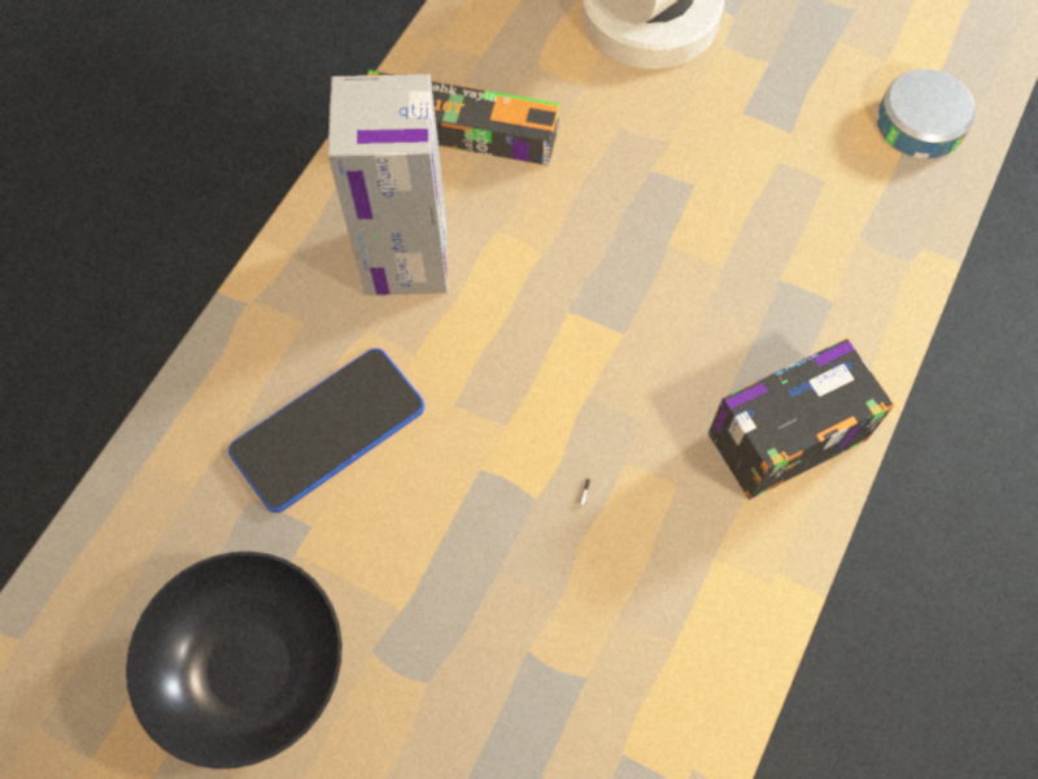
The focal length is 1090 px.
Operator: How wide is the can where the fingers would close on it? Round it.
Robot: I'd say 0.08 metres.
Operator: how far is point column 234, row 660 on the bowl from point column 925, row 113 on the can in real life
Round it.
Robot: 0.78 metres
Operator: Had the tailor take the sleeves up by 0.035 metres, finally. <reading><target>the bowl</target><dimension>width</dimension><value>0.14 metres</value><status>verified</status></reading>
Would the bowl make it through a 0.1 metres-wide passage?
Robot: no
